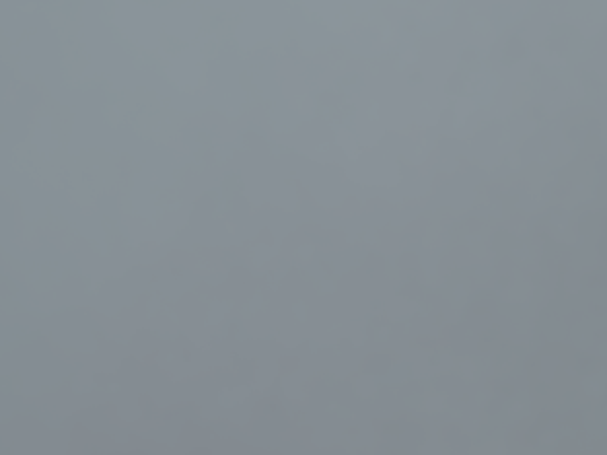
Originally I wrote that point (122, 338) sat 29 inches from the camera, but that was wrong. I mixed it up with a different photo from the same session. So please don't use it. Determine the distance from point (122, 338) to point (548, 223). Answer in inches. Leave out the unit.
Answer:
5.8
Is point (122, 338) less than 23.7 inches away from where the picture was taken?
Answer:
Yes.
